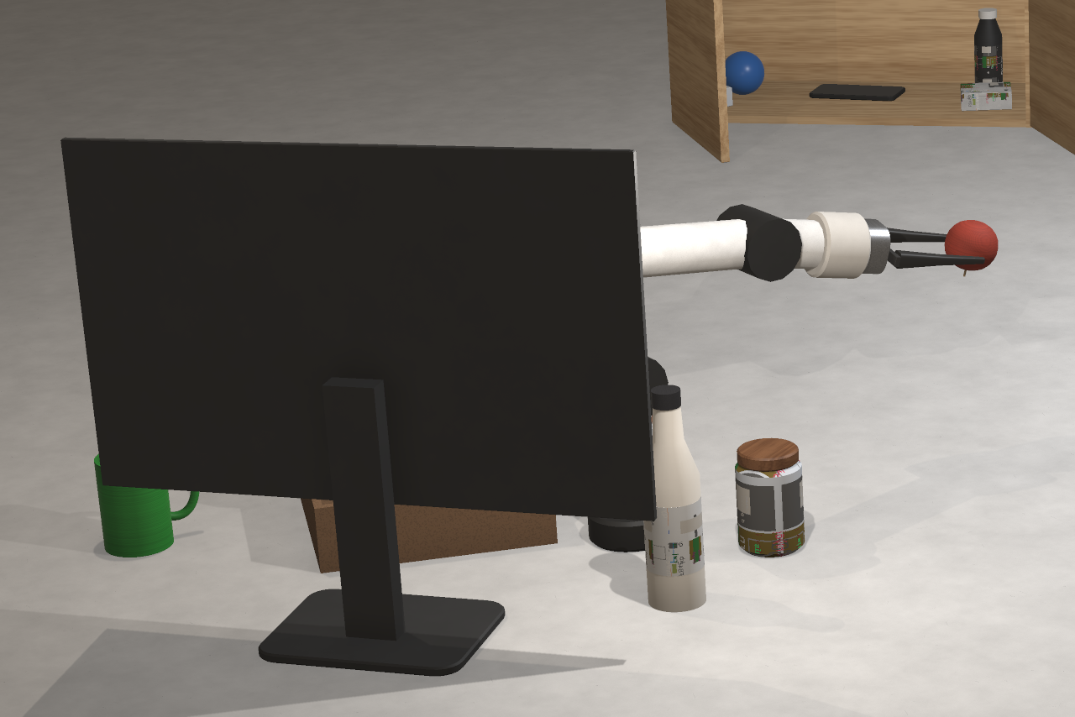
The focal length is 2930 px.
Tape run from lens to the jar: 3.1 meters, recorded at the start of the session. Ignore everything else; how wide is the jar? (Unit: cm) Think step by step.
Distance ≈ 310.0 cm (from the question)
Edges: (737, 499), (802, 496)
Apparent span = √((802 − 737)² + (499 − 496)²) = 65 px
True span = distance × apparent span / focal length = 310.0 × 65 / 2930 = 6.9 cm
